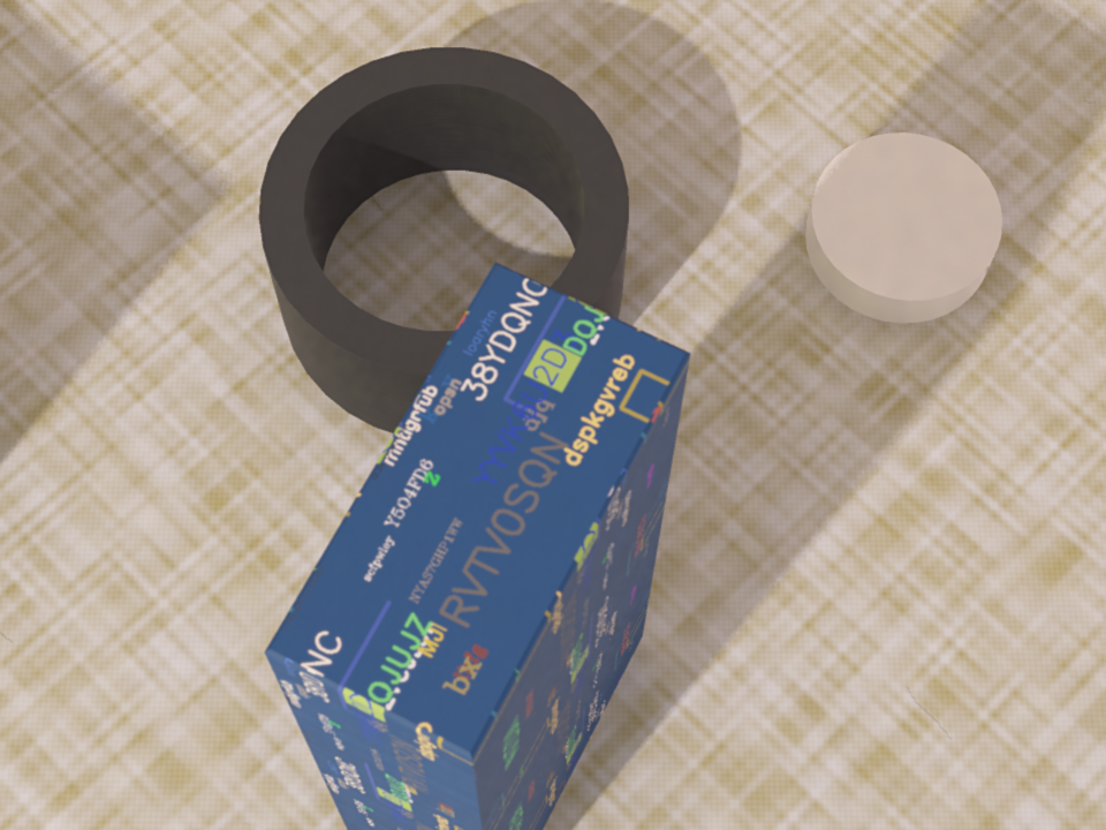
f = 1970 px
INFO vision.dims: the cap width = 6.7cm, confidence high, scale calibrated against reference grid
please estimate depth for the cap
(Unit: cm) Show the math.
True size: about 6.7 cm (given)
Edge pixels: (811, 201), (994, 254)
Size in the image = sqrt((994 - 811)^2 + (254 - 201)^2) = 191 px
Depth = focal length * true size / size in the image = 1970 * 6.7 / 191 = 69.1 cm
